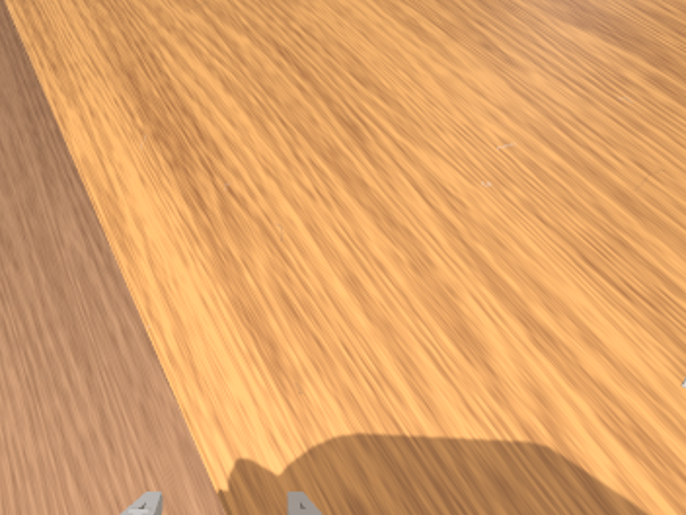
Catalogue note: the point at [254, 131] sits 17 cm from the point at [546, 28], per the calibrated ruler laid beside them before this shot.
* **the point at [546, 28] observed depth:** 34.1 cm
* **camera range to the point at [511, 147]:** 29.5 cm
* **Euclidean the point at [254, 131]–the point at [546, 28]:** 17 cm
